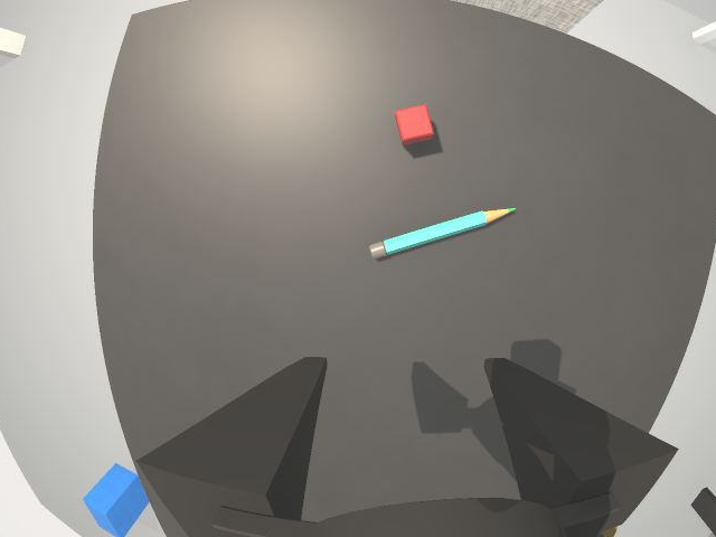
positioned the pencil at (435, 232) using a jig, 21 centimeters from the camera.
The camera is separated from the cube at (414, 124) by 19 centimeters.
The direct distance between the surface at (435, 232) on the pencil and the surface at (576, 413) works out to 15 centimeters.
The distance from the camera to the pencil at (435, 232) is 21 centimeters.
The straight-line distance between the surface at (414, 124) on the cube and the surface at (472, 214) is 7 centimeters.
